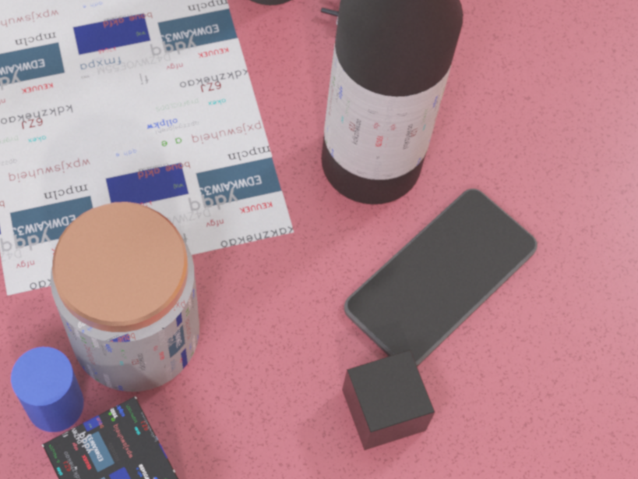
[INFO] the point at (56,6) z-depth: 94 cm.
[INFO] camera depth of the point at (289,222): 87.1 cm.
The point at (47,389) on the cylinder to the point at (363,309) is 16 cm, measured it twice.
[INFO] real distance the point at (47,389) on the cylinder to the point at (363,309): 16 cm.
